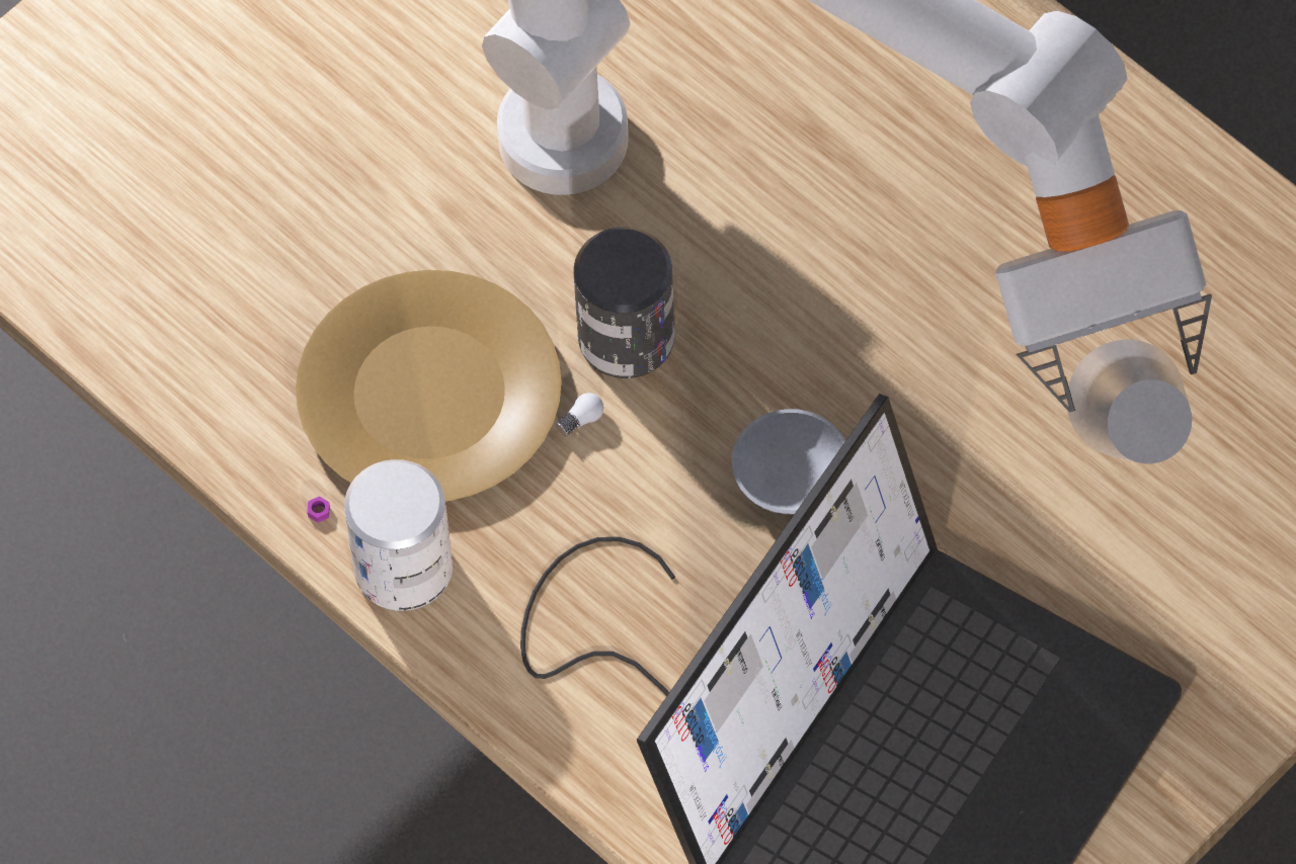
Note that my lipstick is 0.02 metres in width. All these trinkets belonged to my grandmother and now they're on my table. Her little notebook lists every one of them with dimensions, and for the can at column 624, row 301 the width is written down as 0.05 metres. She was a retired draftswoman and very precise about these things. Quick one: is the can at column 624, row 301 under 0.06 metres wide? Yes.
